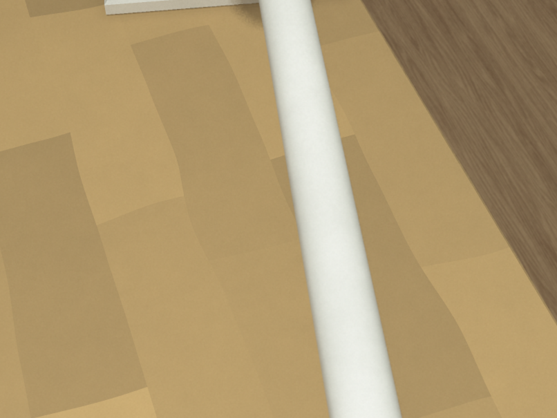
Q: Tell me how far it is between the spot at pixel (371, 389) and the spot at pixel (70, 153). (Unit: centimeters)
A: 38.7 centimeters
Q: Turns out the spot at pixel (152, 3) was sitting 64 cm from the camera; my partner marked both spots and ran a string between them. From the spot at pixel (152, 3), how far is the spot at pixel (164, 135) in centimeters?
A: 10.7 centimeters
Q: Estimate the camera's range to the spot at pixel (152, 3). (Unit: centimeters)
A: 64 centimeters
